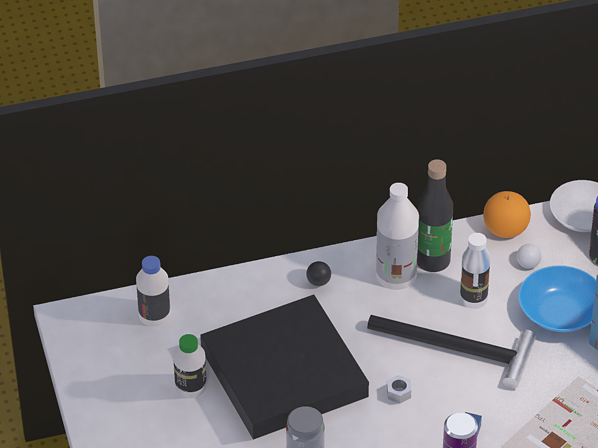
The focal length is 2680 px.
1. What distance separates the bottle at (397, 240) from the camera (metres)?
Close to 4.48 metres.
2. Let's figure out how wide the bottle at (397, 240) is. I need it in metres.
Around 0.07 metres across.
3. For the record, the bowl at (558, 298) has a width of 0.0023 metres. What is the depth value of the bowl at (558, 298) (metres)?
That's 4.56 metres.
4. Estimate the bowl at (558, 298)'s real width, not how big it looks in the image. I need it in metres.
0.0023 metres can't be right. It looks like about 0.13 metres.
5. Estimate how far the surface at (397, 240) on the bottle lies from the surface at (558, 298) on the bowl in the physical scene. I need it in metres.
Just about 0.3 metres.
